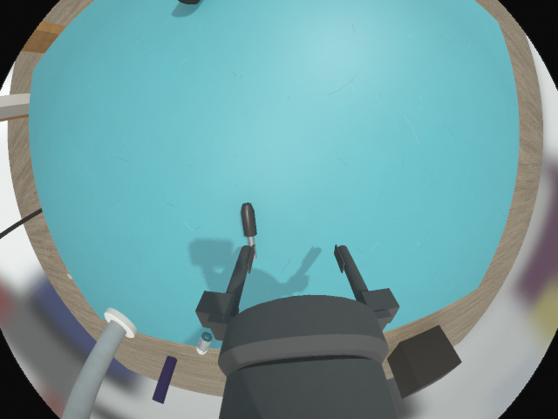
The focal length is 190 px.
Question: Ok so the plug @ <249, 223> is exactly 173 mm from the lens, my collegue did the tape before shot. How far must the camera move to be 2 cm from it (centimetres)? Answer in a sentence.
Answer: That would be 15.3 cm.

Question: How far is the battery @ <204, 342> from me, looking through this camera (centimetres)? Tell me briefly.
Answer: 24.5 cm from the camera.

